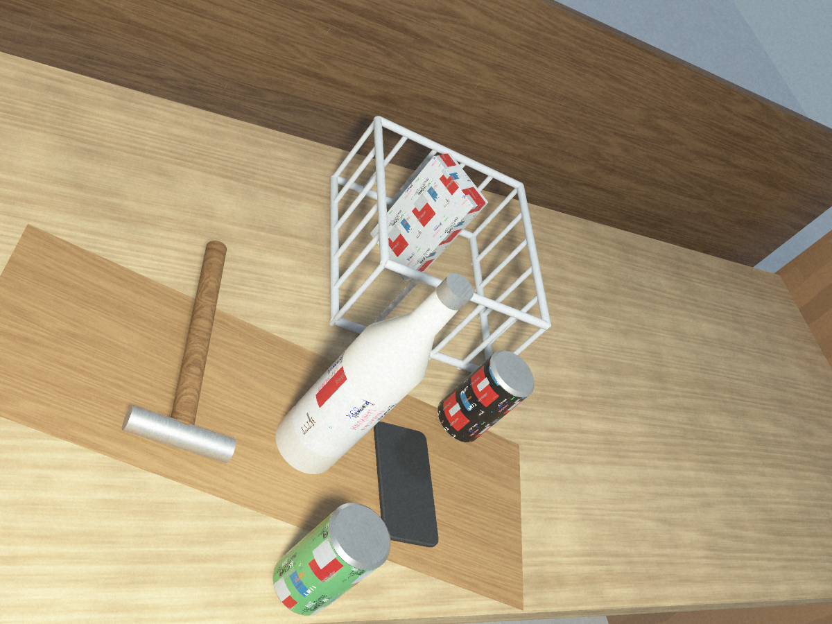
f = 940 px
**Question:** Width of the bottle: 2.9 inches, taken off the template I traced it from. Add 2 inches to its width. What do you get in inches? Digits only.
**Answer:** 4.9

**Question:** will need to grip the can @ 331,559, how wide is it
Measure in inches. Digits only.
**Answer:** 2.5

